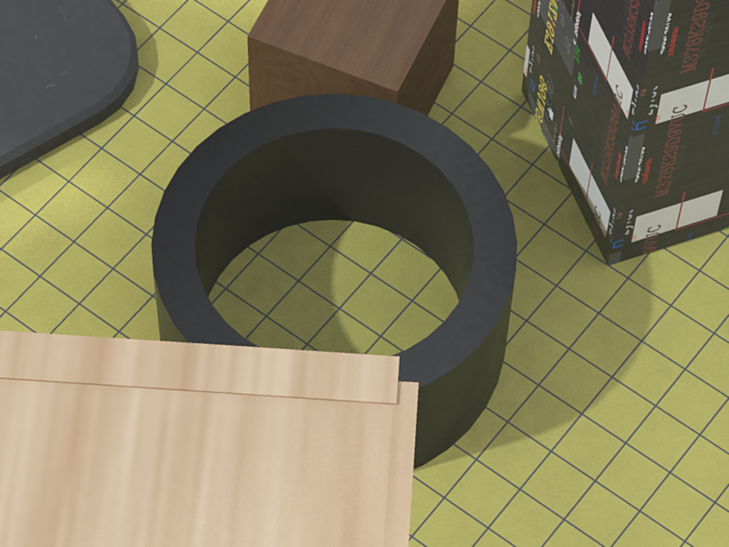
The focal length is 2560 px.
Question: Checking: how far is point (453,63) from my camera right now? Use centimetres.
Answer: ~78.4 cm

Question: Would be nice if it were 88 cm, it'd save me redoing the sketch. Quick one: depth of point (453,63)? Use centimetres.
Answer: ~78.4 cm

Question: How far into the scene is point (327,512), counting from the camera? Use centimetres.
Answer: ~41.7 cm

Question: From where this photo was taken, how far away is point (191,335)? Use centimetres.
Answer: ~68 cm

